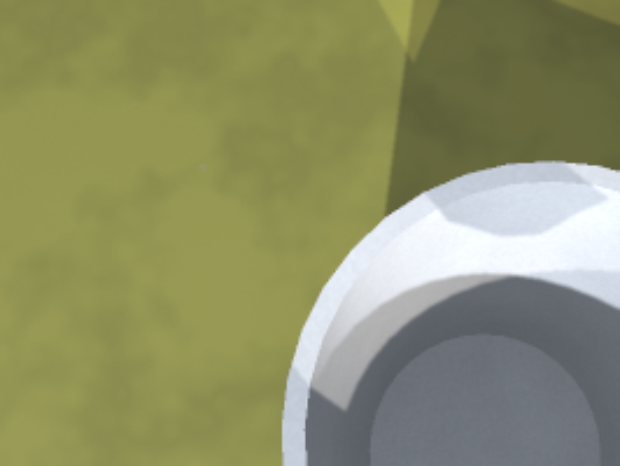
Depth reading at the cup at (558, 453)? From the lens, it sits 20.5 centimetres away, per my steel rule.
20.5 centimetres.
